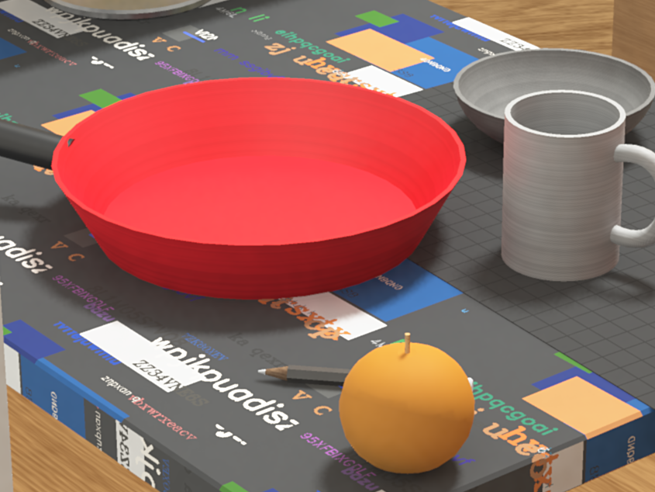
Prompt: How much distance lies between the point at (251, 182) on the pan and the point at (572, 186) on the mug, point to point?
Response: 0.23 m

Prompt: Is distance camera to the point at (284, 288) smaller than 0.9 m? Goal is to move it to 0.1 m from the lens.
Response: No

